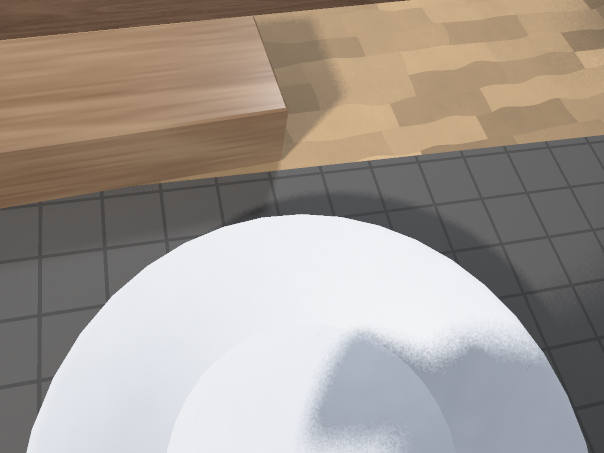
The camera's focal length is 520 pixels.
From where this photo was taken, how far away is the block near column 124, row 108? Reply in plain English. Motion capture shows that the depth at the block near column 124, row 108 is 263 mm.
The block near column 124, row 108 has a depth from the camera of 263 mm.
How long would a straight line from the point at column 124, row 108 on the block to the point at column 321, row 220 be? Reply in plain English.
Taking depth into account, the point at column 124, row 108 on the block and the point at column 321, row 220 are 116 mm apart.
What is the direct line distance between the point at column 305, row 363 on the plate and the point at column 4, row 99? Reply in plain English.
The segment joining the point at column 305, row 363 on the plate and the point at column 4, row 99 has a length of 199 mm.
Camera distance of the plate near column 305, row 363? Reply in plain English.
The range from the camera to the plate near column 305, row 363 is 256 mm.
